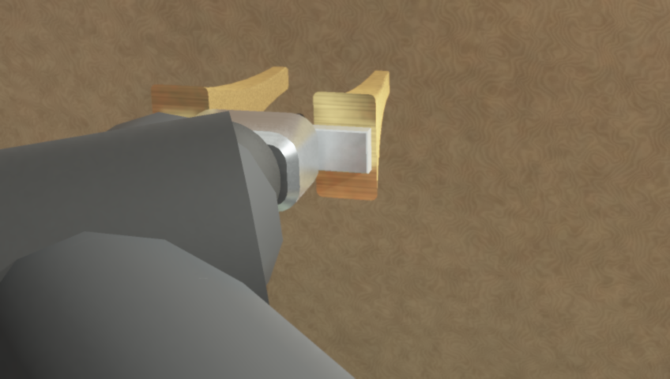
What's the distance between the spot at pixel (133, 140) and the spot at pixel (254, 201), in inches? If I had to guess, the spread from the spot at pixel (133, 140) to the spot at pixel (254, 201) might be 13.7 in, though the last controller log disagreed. 2.4 in
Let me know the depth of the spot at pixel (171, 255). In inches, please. 9.2 in
